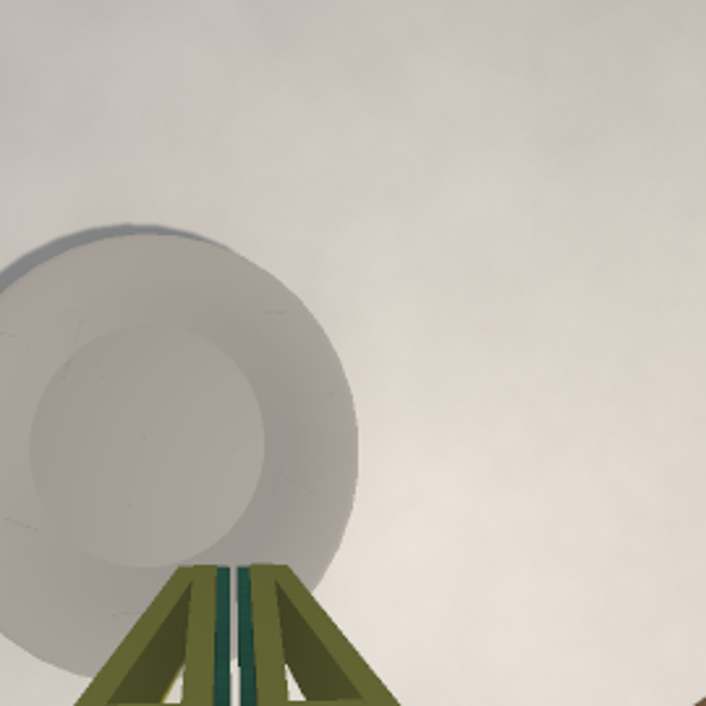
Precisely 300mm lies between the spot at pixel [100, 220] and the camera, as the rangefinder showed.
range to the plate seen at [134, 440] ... 300mm
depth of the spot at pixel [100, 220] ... 300mm
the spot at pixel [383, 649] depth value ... 326mm
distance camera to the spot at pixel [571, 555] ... 344mm
